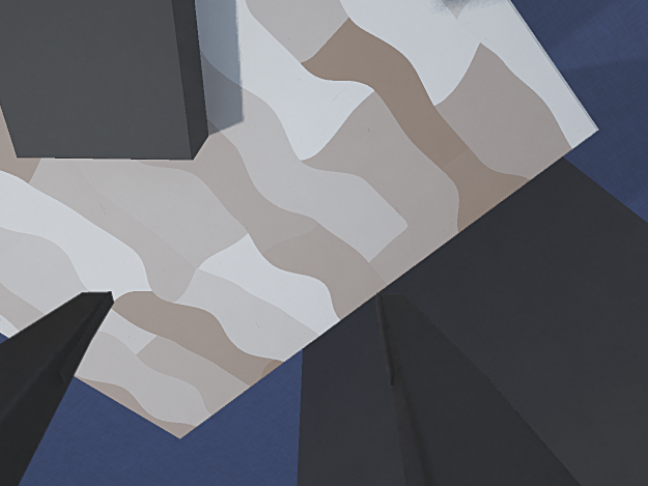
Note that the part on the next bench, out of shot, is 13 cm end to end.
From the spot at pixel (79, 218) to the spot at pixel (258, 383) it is 127 cm.
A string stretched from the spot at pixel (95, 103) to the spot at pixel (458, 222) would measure 27.9 cm.
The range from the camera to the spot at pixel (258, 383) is 156.1 cm.
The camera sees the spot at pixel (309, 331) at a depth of 44.9 cm.
